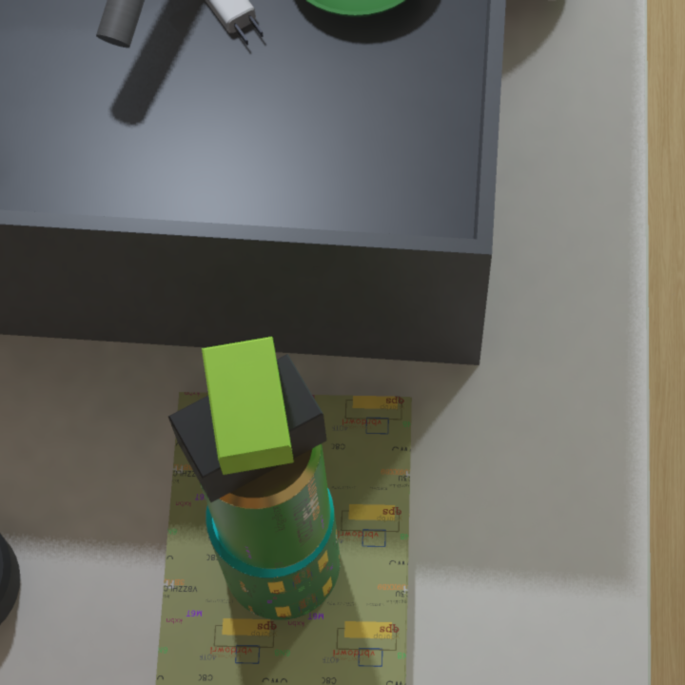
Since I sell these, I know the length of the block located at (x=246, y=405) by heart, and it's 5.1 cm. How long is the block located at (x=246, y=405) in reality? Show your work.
Real size = 5.1 cm, as given
Answer: 5.1 cm
